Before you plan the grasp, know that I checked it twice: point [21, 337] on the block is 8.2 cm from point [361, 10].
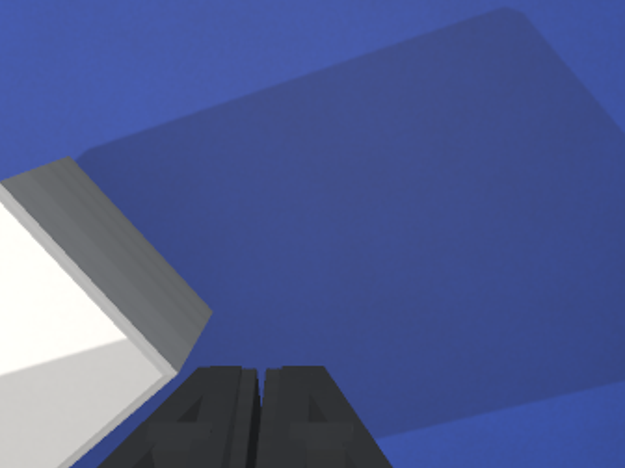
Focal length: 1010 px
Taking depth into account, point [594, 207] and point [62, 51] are 10.3 cm apart.
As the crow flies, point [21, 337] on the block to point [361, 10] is 8.2 cm.
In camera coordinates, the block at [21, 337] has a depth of 15.5 cm.
